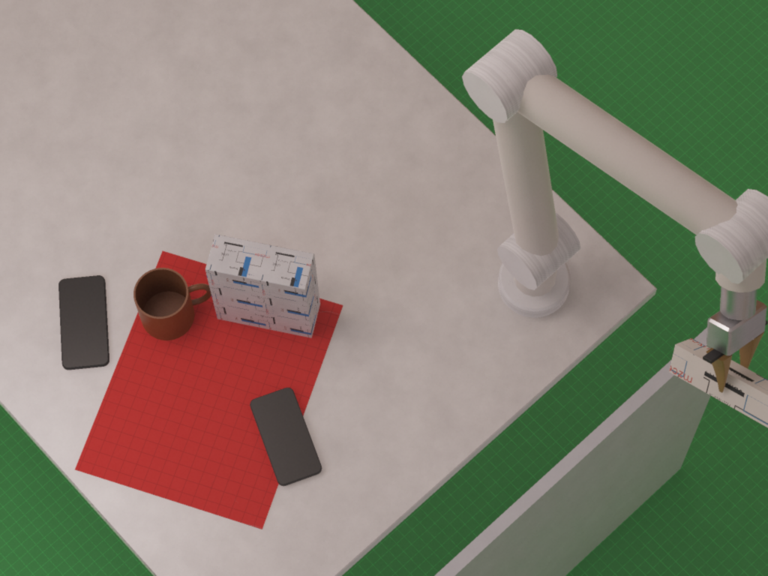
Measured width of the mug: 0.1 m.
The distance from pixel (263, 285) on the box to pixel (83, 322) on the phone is 0.3 m.
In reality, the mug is 0.1 m wide.
